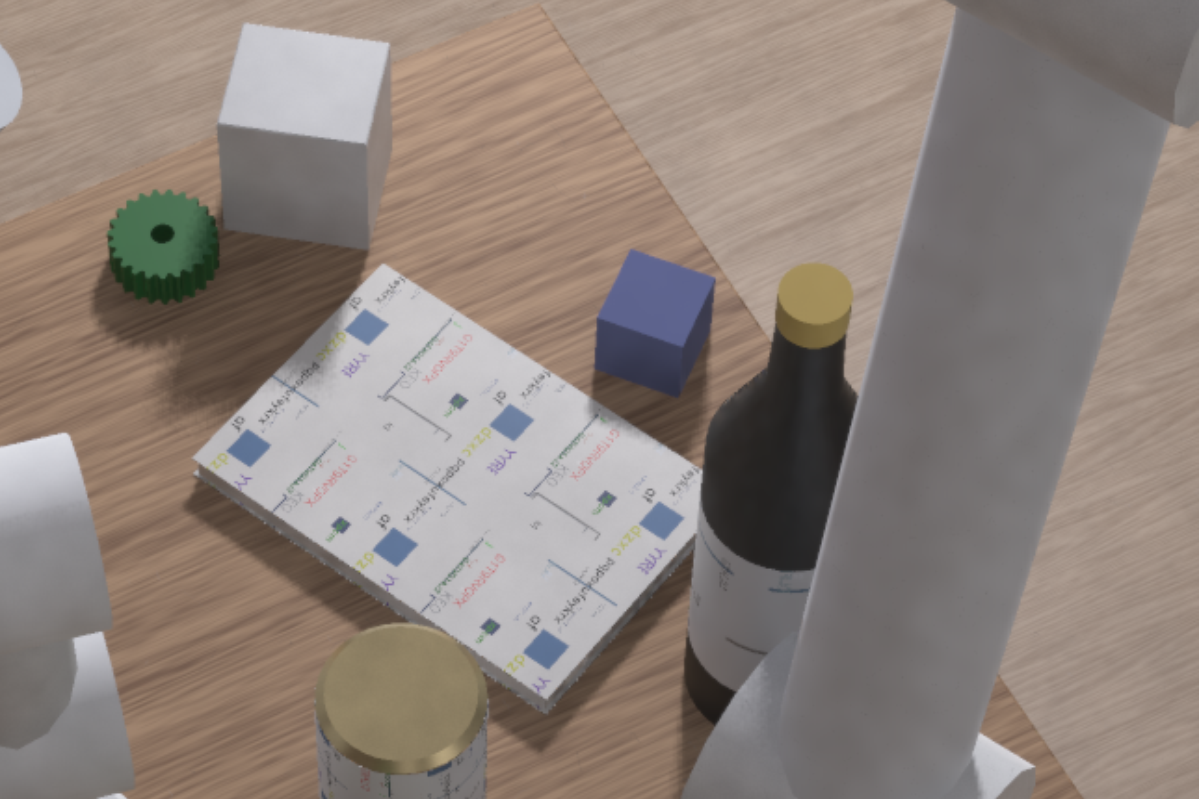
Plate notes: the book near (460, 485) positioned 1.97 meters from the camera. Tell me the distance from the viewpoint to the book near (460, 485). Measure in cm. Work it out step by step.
Distance from the camera ~ 197.0 cm (given)
There's nothing to calculate: the depth is 197.0 cm.
